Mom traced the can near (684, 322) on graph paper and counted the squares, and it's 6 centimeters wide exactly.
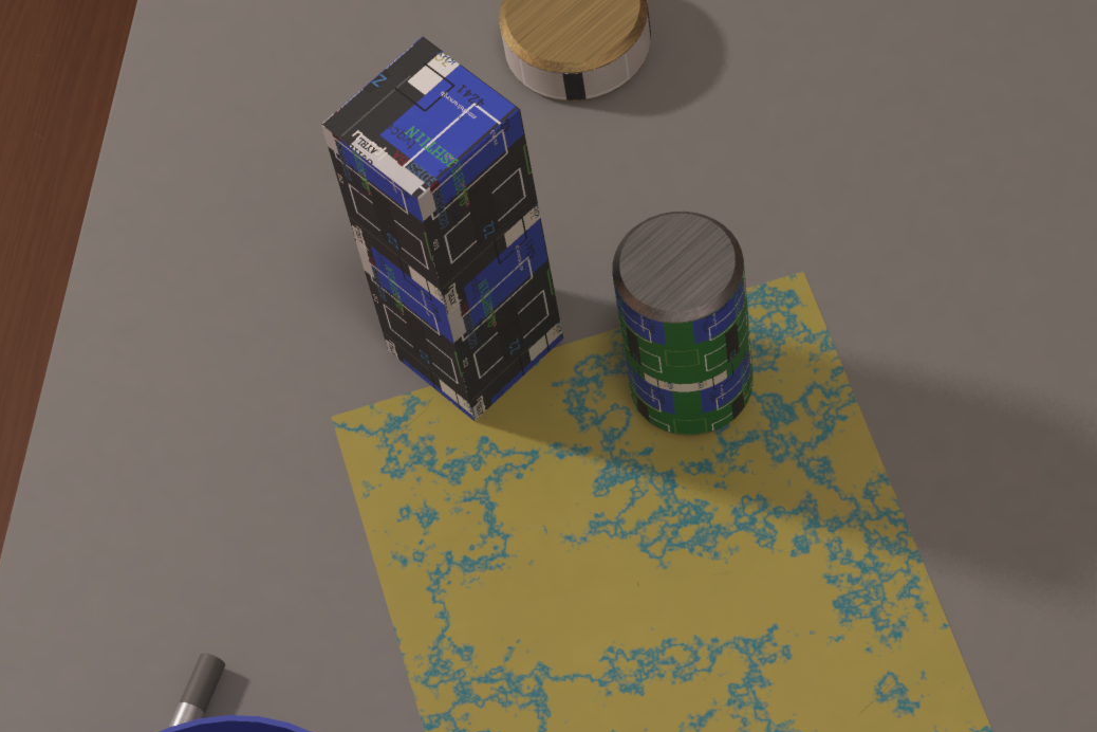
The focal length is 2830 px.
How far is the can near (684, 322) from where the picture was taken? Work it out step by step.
Real size = 6.0 cm, as given
Edges: (621, 330), (747, 316)
Apparent size = sqrt((747 - 621)^2 + (330 - 316)^2) = 127 px
Depth = focal length * real size / apparent size = 2830 * 6.0 / 127 = 133.7 cm
